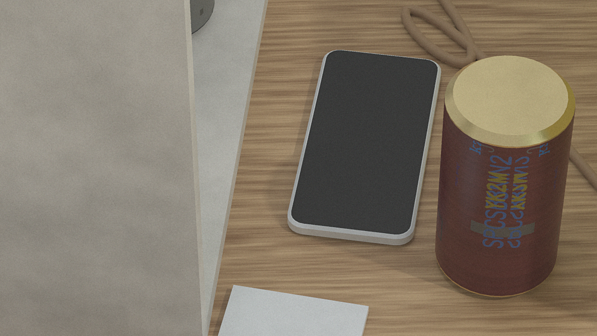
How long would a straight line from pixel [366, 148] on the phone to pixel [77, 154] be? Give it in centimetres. 24.5
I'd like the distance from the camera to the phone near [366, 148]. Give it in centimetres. 121
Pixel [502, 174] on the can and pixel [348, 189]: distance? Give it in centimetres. 13.9
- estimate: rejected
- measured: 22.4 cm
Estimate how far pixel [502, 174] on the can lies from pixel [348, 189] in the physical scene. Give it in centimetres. 22.4
